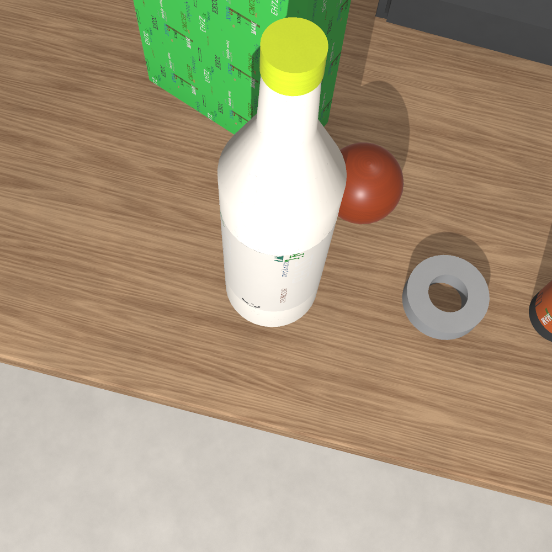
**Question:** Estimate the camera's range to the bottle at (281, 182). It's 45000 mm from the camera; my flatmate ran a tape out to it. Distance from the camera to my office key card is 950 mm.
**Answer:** 45000 mm can't be right. It looks like about 391 mm.

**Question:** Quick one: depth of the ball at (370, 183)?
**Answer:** 569 mm

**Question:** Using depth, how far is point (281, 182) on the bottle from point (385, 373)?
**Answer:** 242 mm

